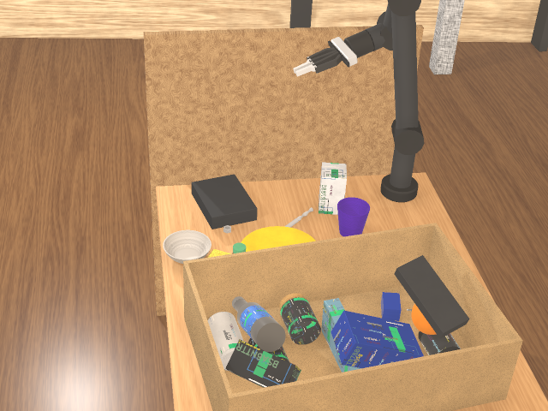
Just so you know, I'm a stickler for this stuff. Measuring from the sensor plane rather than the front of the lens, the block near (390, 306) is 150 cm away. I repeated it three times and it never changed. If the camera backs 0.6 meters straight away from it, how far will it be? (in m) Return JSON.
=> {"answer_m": 2.1}
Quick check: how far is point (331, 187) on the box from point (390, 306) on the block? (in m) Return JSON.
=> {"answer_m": 0.31}
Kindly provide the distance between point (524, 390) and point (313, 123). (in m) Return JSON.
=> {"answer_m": 0.82}
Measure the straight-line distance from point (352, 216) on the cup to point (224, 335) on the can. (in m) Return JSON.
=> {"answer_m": 0.39}
